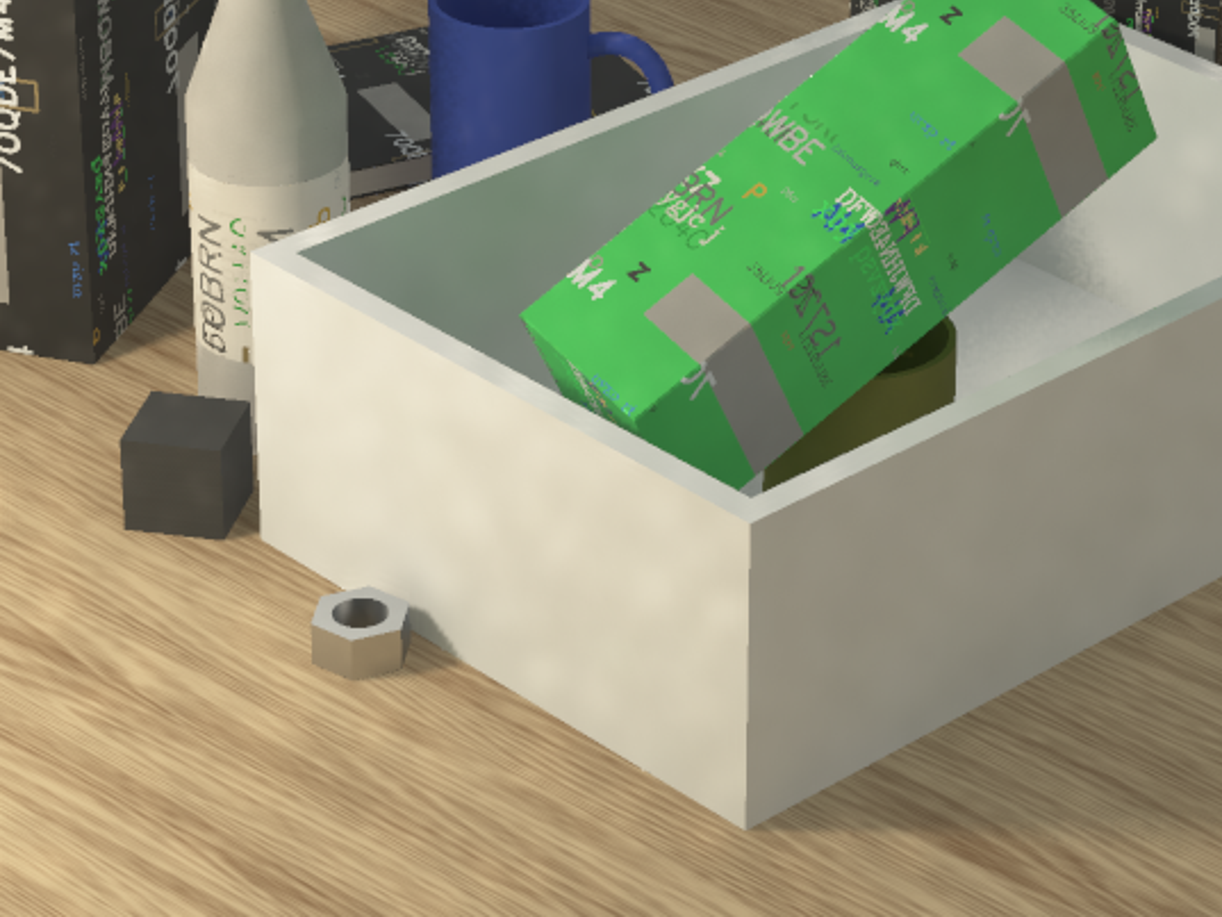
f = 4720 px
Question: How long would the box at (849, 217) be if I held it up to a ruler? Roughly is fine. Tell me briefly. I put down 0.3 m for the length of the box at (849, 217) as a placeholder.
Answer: Looks like 0.2 m.

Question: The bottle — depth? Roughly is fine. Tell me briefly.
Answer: It's roughly 1.7 m from the lens.

